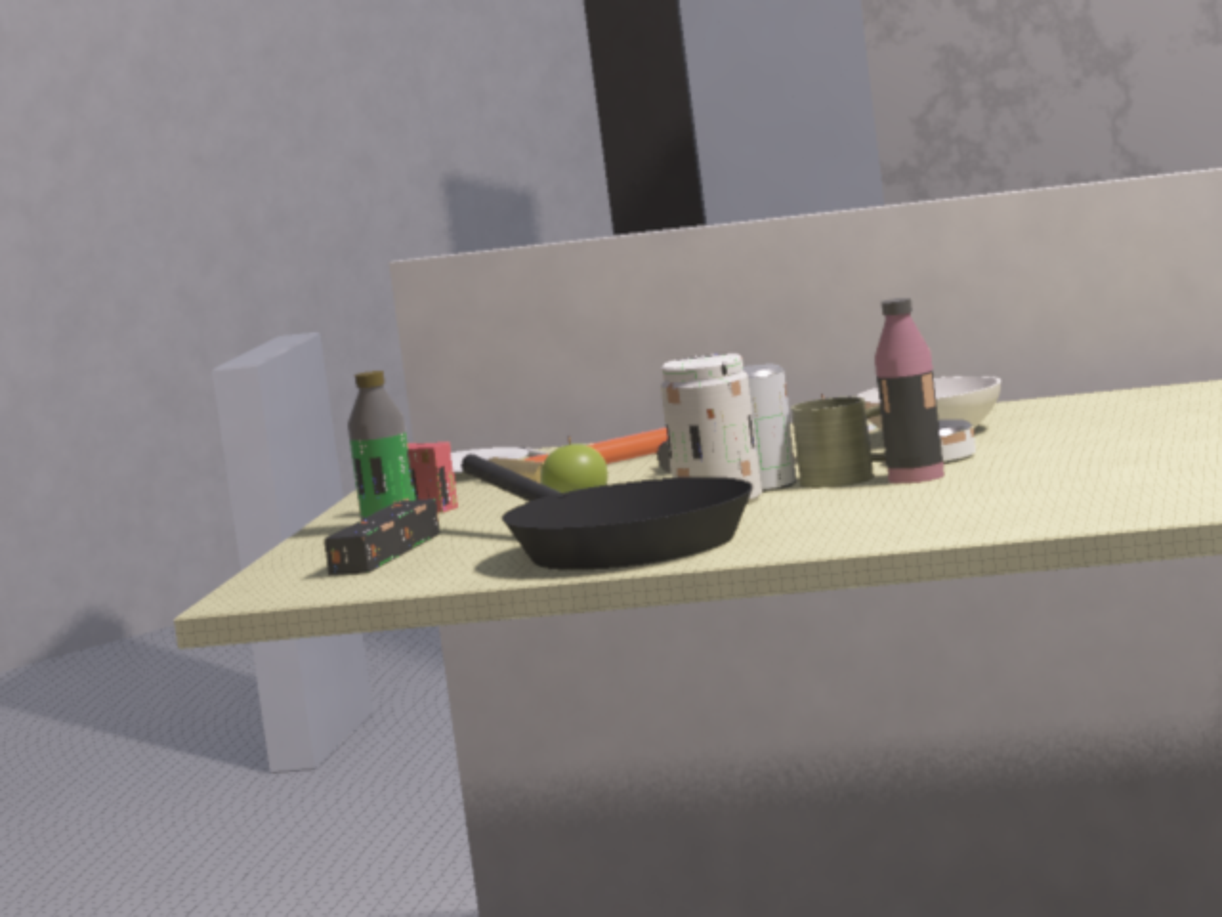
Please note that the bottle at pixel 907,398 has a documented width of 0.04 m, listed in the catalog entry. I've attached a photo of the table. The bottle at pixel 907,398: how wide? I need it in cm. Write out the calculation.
True span = 4.0 cm (your figure)
So the width is 4.0 cm.
